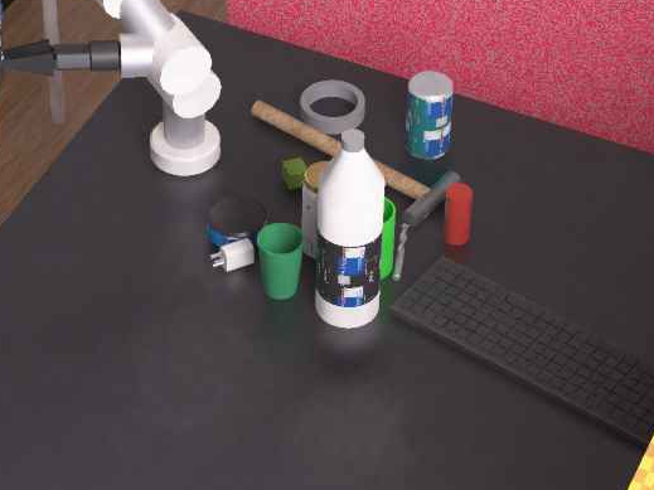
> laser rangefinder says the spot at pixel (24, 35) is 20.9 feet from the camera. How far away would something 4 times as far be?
That would be 83.6 feet.
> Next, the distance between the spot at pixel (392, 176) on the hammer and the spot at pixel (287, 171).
0.6 feet
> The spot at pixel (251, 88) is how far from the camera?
14.7 feet from the camera.
